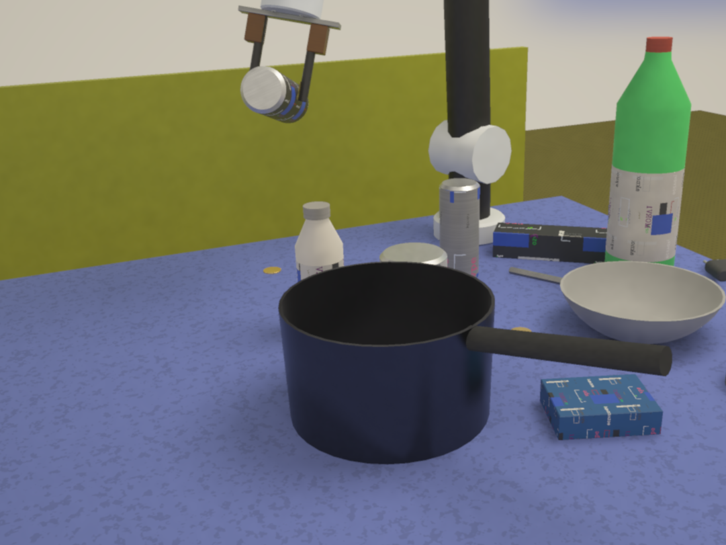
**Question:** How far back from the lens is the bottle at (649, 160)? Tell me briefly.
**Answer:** Maybe 37.9 inches.

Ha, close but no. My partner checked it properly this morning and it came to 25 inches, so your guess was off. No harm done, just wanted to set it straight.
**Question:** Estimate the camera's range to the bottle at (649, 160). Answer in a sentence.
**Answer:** No need to estimate: it's 25 inches.

